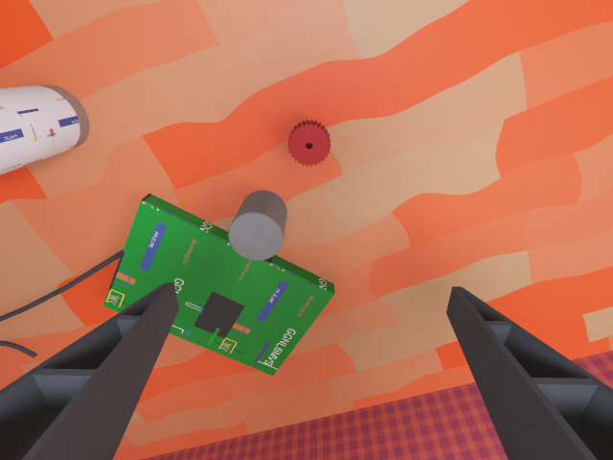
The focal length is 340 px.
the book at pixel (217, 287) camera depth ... 38.6 centimeters
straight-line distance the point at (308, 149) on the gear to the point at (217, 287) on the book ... 18.8 centimeters
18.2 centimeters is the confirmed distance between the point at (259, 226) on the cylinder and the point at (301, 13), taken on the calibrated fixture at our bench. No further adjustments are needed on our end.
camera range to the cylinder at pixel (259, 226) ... 30.4 centimeters
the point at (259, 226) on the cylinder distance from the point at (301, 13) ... 18.2 centimeters
